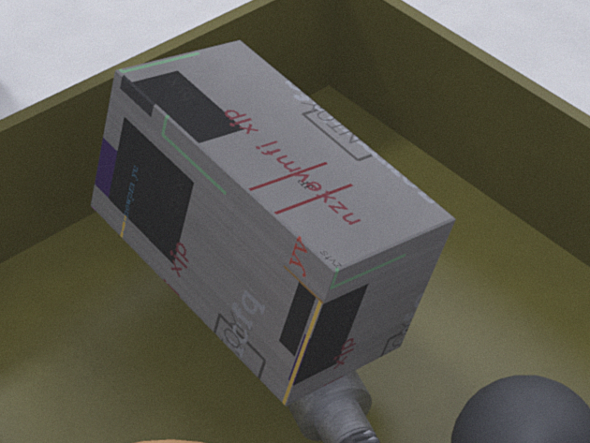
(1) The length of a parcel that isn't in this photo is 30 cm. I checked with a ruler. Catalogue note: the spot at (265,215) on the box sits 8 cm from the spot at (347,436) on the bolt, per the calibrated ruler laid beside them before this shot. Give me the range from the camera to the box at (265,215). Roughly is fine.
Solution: Roughly 36 cm
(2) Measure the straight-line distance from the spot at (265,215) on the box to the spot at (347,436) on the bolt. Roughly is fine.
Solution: 8 cm
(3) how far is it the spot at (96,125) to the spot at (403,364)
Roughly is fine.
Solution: Roughly 15 cm
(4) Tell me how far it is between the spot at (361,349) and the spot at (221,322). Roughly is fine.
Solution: Roughly 5 cm
